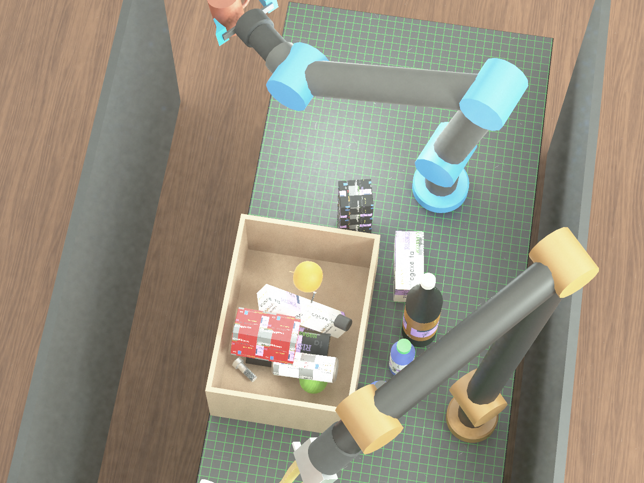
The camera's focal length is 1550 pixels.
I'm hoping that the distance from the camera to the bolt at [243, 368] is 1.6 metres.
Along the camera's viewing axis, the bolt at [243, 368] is 3.32 metres out.
